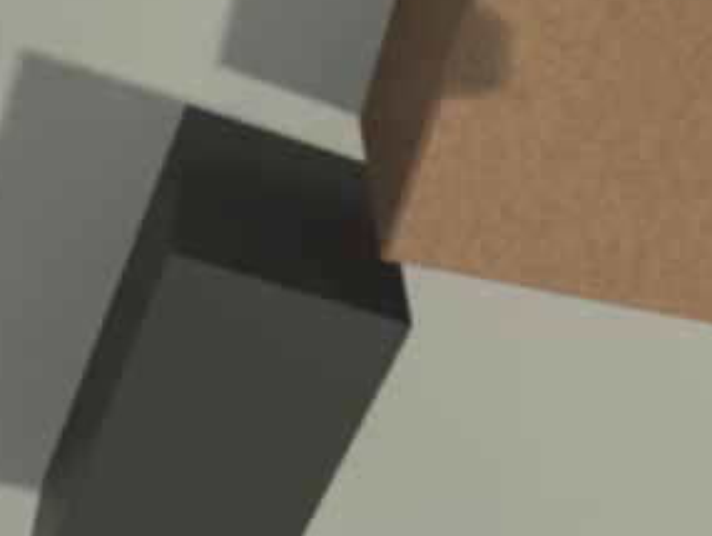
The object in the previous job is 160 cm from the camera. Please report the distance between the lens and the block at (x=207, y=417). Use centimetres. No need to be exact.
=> The camera sees the block at (x=207, y=417) at a depth of 16 cm.
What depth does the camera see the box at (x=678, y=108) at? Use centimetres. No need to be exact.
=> The depth at the box at (x=678, y=108) is 14 cm.
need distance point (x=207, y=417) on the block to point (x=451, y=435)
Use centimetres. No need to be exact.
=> The 3D distance between point (x=207, y=417) on the block and point (x=451, y=435) comes to 7 cm.
